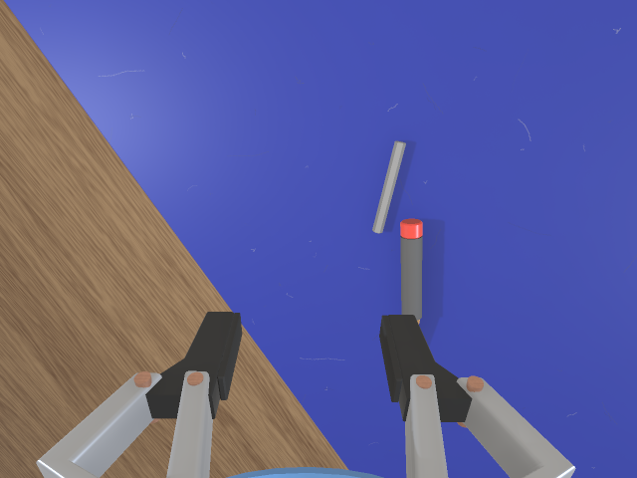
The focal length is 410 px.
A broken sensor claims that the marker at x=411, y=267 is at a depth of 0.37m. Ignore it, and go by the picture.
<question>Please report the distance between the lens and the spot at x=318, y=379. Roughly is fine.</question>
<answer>Around 0.37m.</answer>
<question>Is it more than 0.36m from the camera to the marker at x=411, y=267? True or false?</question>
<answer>False.</answer>
